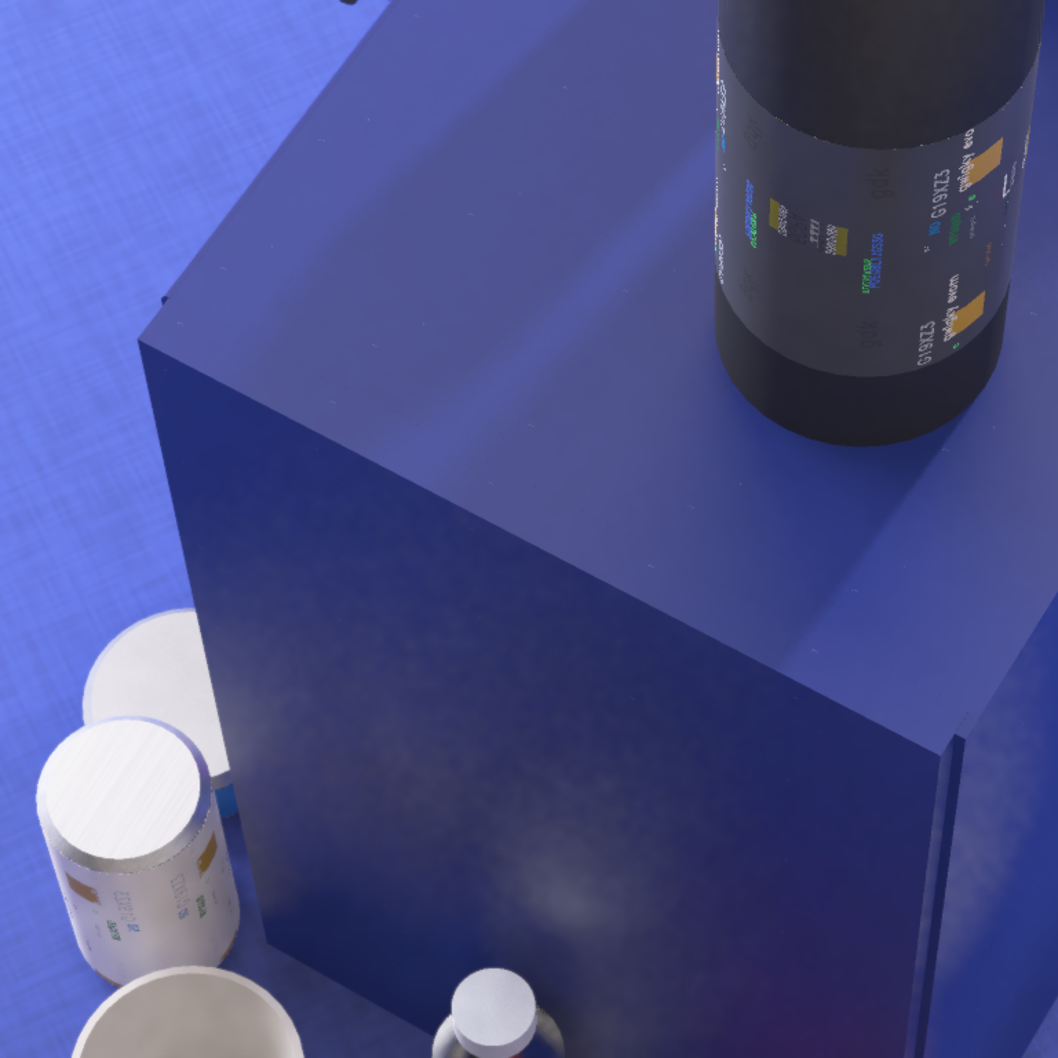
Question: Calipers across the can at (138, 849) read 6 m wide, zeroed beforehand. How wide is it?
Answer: Roughly 6 centimeters. The 6 m figure must have the wrong number or unit.

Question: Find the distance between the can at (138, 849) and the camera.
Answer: ~154 centimeters.

